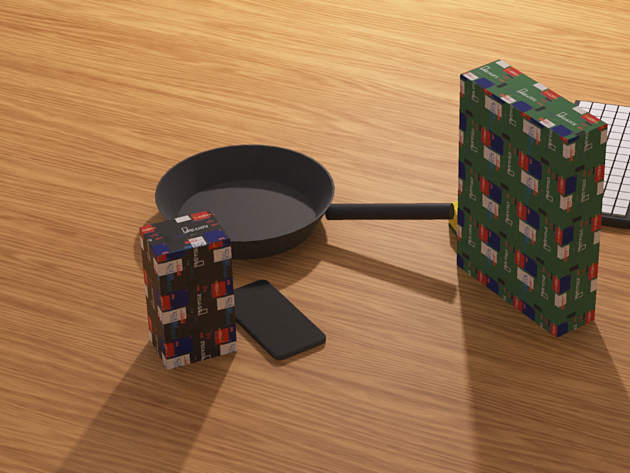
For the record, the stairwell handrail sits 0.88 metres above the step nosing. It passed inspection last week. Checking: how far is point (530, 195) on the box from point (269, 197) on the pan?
0.46 metres
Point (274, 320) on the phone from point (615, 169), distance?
0.56 metres
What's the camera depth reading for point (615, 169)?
2.6 metres
